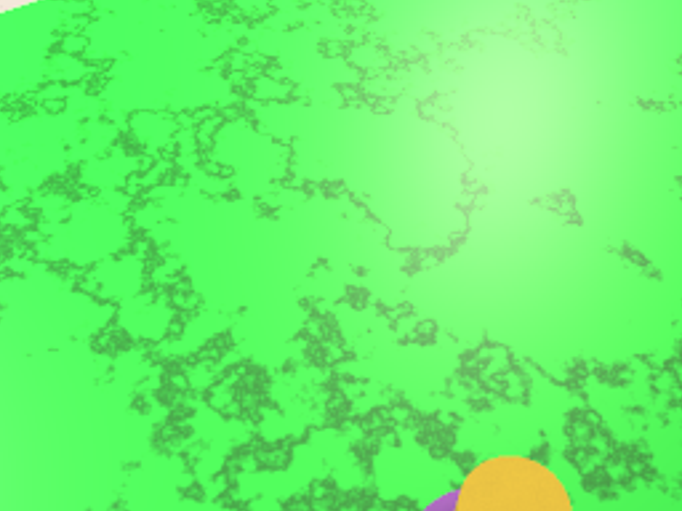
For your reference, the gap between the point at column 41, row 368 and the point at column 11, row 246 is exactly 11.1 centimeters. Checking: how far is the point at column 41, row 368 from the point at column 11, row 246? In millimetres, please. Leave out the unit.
111
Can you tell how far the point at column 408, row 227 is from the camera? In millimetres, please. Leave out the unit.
596
